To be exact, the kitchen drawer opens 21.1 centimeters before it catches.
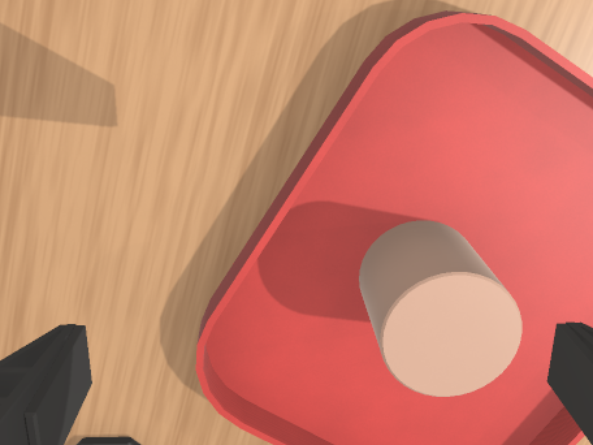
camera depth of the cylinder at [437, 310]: 24 centimeters
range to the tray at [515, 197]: 28.7 centimeters
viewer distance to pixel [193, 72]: 26.5 centimeters
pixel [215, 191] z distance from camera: 28.2 centimeters
